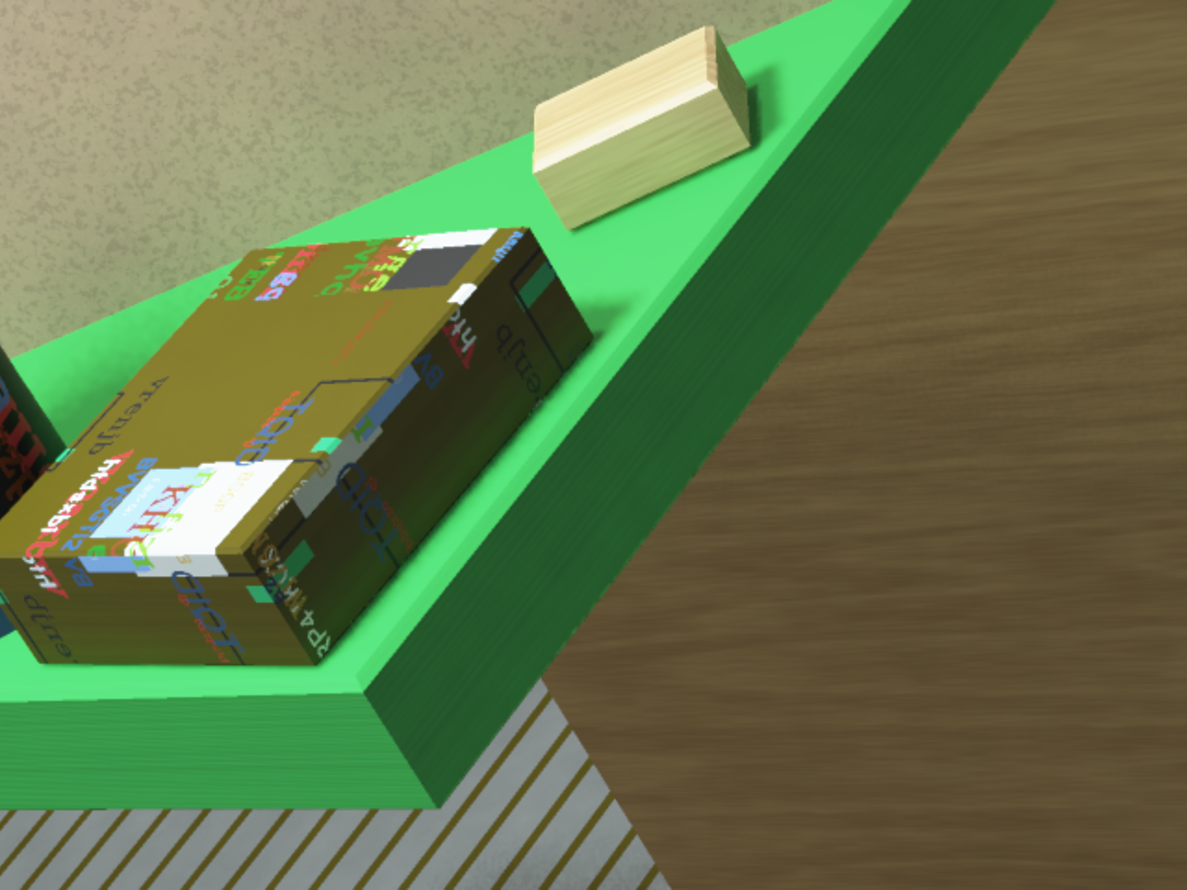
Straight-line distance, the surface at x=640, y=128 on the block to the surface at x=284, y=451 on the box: 110 mm.
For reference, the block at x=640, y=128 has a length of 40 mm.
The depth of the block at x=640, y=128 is 828 mm.
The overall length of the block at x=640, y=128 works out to 40 mm.
